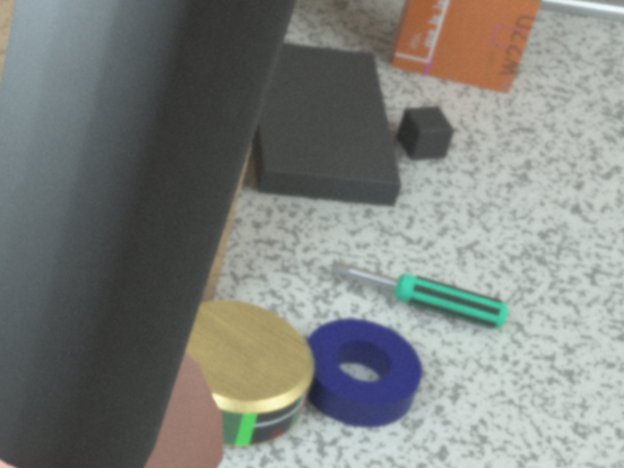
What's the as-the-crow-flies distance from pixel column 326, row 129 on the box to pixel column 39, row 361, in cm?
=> 60.9 cm
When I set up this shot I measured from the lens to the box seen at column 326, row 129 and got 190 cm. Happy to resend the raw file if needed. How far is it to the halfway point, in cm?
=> 95 cm
